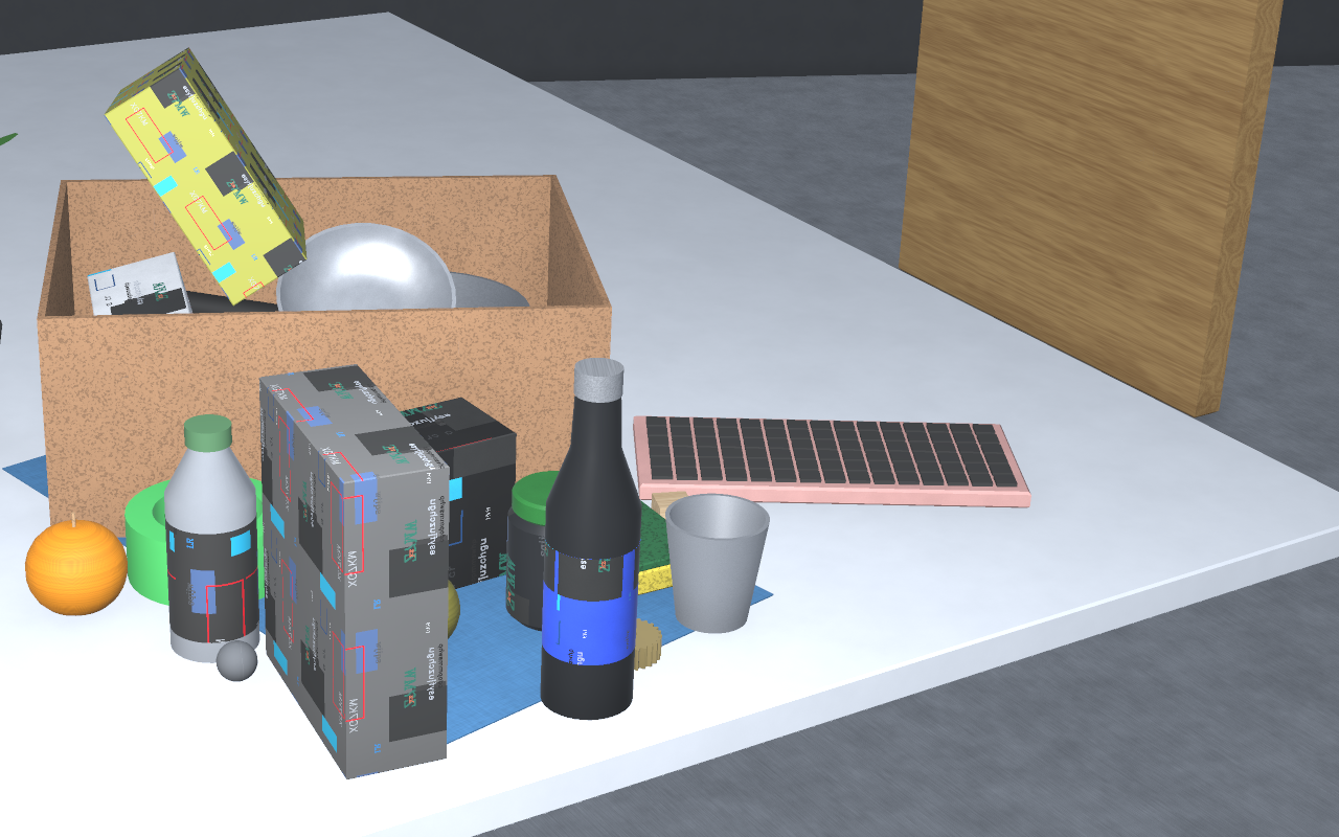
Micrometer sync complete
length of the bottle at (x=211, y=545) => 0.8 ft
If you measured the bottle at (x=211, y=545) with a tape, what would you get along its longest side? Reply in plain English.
The longest visible dimension of the bottle at (x=211, y=545) is 0.8 ft.

